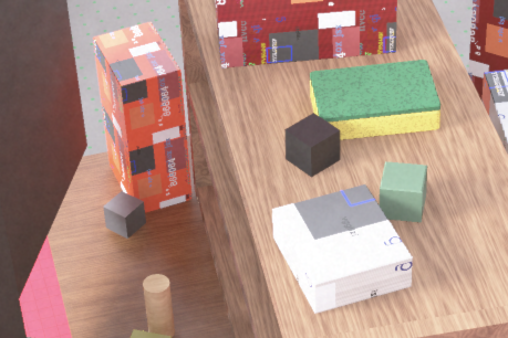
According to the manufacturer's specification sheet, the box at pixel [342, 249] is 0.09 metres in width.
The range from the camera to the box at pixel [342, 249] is 1.31 metres.
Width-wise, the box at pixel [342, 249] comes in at 0.09 metres.
